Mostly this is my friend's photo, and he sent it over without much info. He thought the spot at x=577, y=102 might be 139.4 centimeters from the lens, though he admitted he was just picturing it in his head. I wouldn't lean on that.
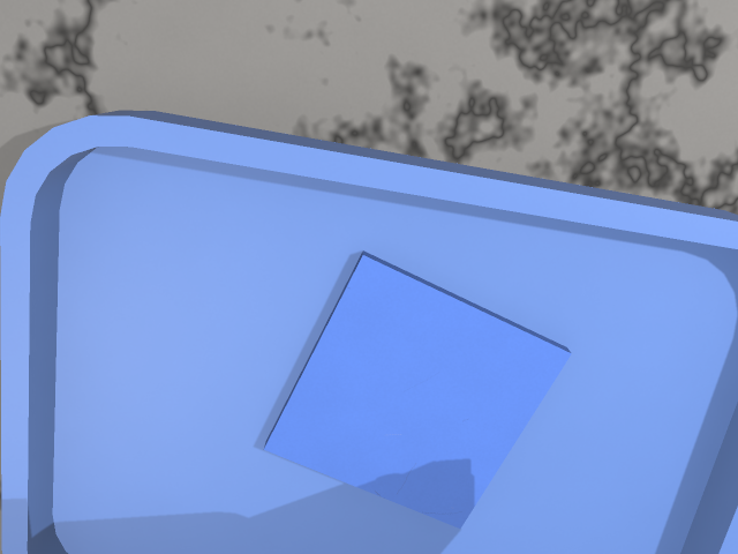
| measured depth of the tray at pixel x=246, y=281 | 17.7 centimeters |
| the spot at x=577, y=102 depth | 16.6 centimeters |
